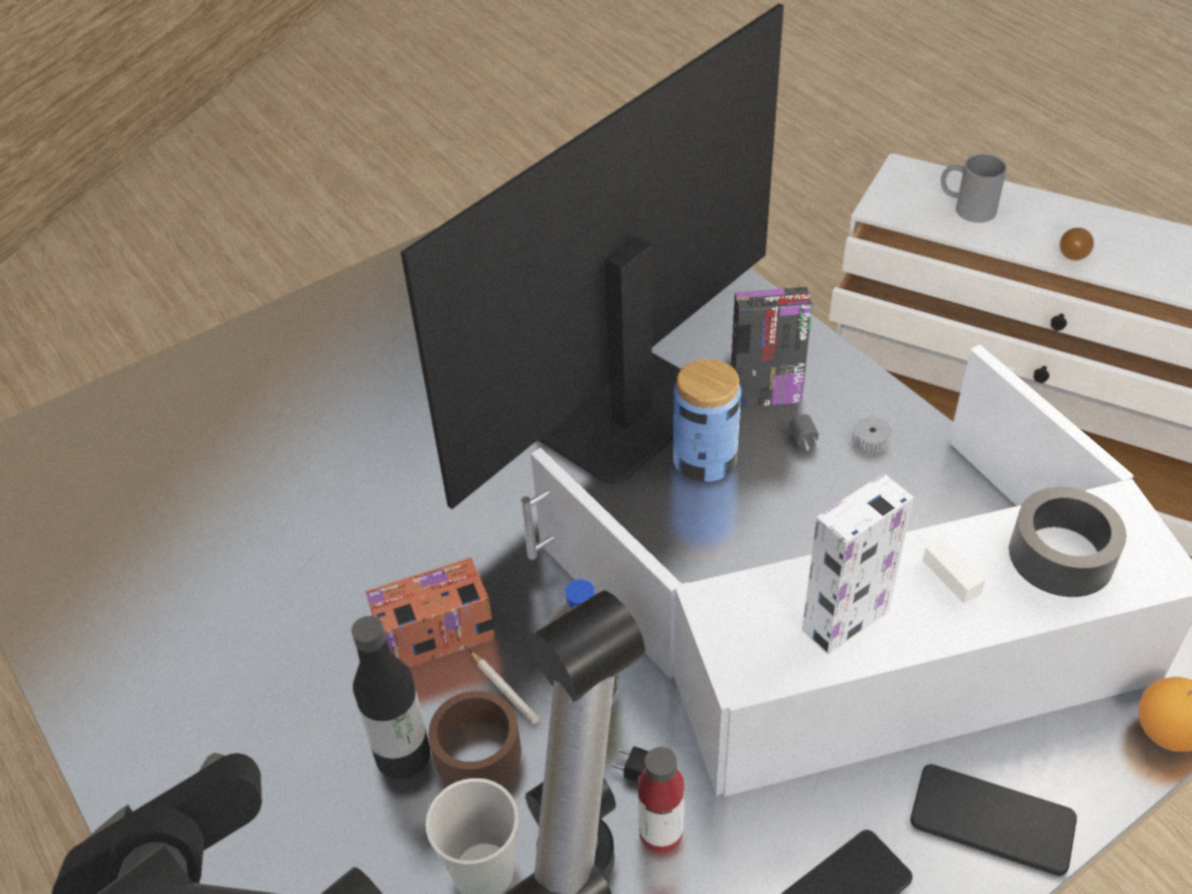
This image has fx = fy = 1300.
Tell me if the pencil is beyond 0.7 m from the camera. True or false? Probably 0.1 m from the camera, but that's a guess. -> true
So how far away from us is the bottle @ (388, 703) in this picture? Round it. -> 1.3 m
